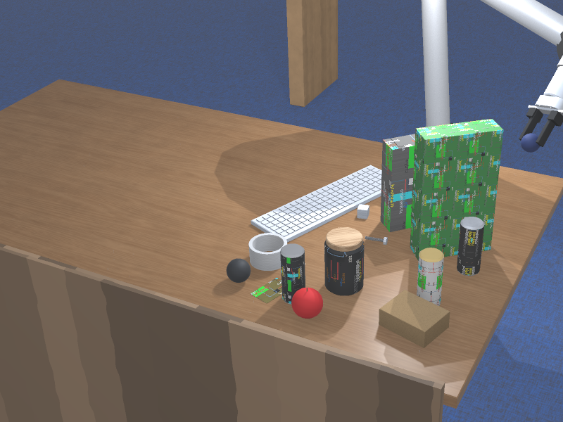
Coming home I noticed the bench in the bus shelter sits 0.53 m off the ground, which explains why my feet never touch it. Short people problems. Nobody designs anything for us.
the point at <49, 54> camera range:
5.32 m
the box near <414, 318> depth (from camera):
1.8 m
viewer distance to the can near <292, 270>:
1.87 m
